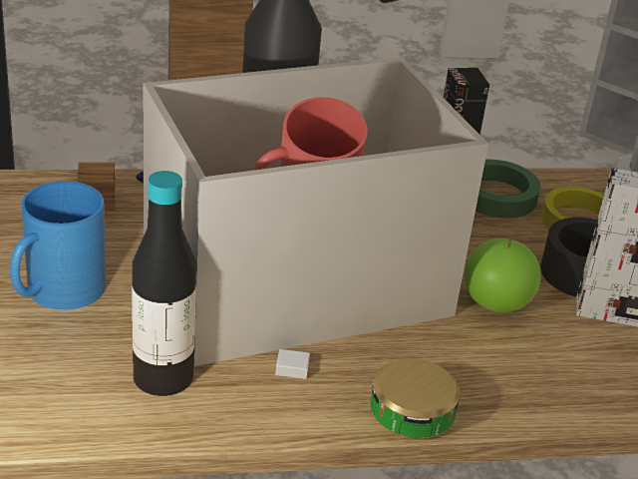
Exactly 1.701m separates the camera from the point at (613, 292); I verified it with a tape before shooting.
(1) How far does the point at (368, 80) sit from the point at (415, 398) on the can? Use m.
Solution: 0.518
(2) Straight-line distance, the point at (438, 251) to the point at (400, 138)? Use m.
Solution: 0.235
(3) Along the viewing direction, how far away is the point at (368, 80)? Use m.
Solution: 1.731
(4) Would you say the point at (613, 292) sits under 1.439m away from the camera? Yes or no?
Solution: No.
